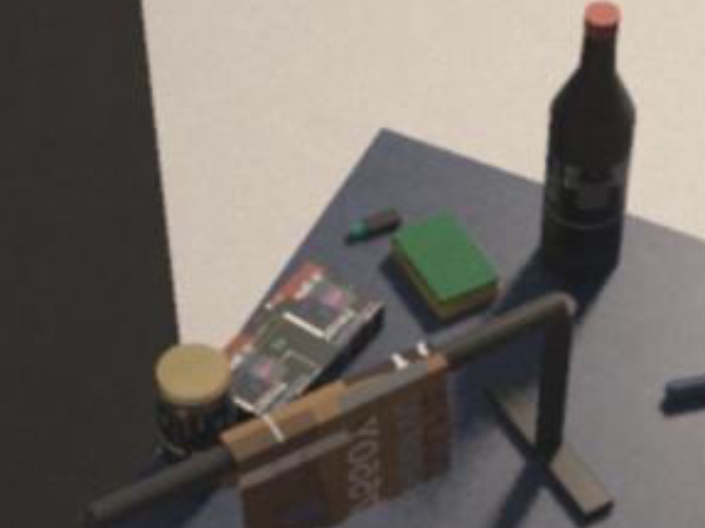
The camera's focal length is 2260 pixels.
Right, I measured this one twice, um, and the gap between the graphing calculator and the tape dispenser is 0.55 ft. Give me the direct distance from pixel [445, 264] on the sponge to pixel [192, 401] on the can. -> 1.1 ft
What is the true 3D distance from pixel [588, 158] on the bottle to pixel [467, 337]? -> 0.9 ft
